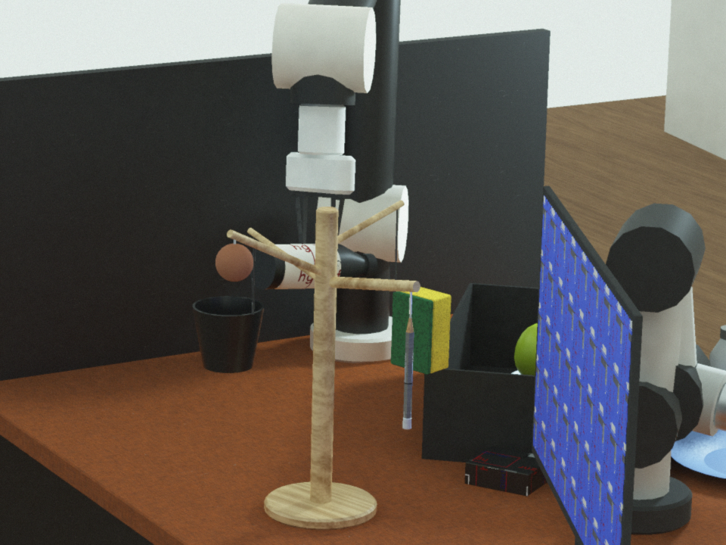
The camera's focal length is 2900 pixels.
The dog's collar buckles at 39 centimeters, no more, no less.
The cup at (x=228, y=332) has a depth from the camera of 347 centimeters.
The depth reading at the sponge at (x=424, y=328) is 346 centimeters.
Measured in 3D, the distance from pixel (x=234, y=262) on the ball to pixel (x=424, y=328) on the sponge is 32 centimeters.
